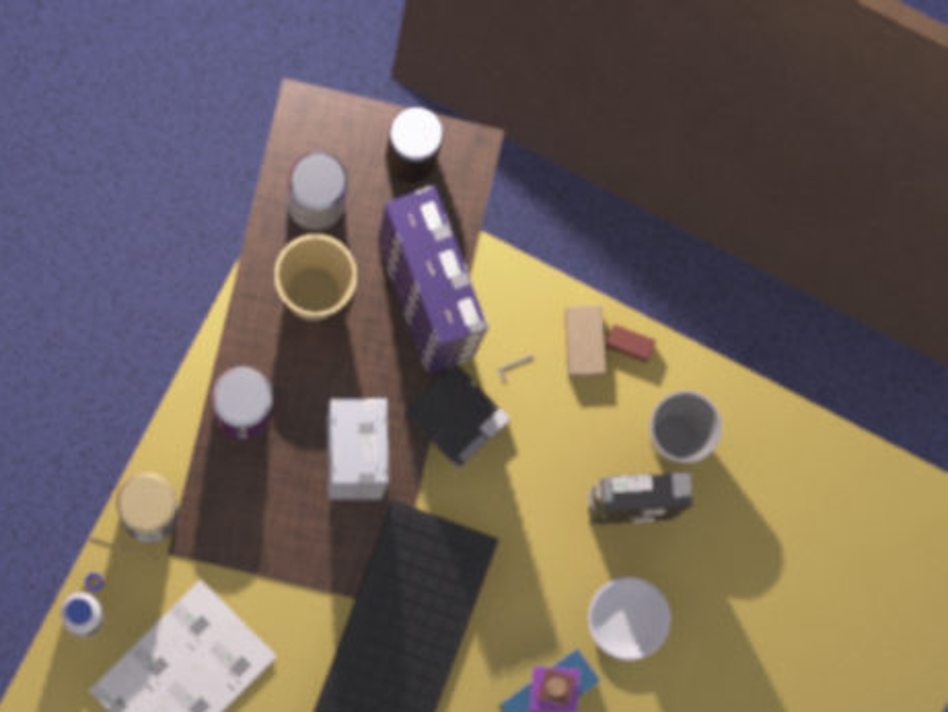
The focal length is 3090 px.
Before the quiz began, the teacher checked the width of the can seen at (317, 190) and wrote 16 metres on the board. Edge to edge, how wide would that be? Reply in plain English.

Roughly 0.06 metres. The 16 metres figure must have the wrong number or unit.

